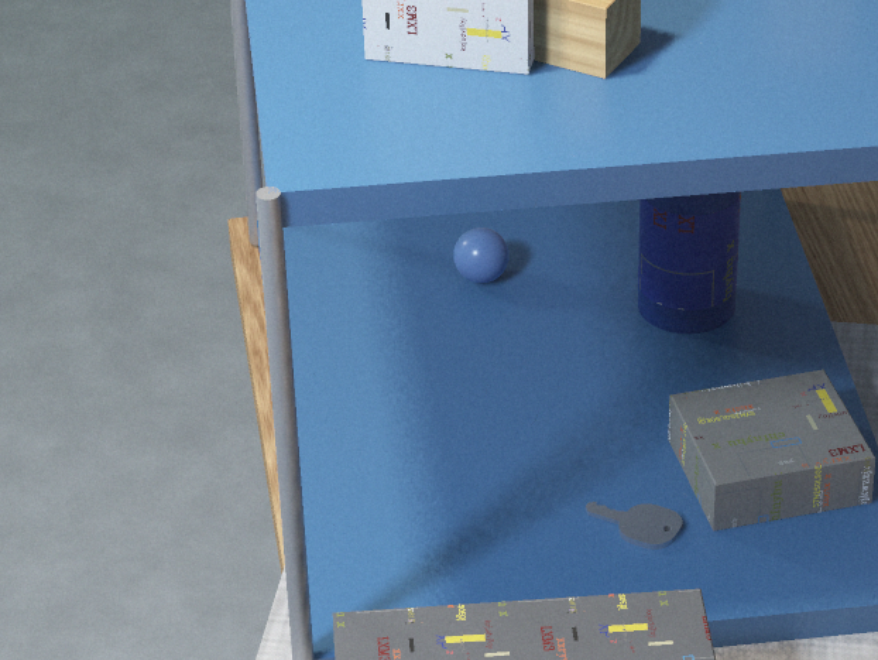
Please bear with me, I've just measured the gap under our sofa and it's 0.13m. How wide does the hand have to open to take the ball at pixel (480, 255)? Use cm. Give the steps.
Distance from the camera ~ 147.0 cm
Edge pixels: (453, 255), (507, 255)
Span in the image = 507 - 453 = 54 px
Focal length ~ 2810 px
Actual span = distance from the camera * span in the image / focal length = 147.0 * 54 / 2810 = 2.8 cm
